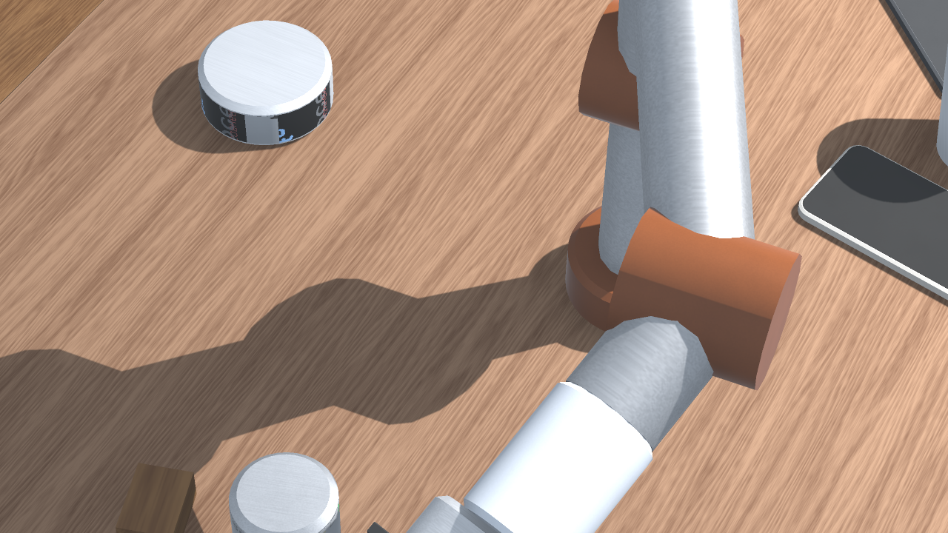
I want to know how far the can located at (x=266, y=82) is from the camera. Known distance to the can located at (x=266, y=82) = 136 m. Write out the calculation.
136 m can't be right, so I'll go by the picture.
True span ≈ 8.4 cm
Endpoints: (199, 82), (332, 82)
Apparent span = 332 - 199 = 133 px
Focal length ≈ 2170 px
Distance from the camera = focal length · true span / apparent span = 2170 · 8.4 / 133 = 137.1 cm
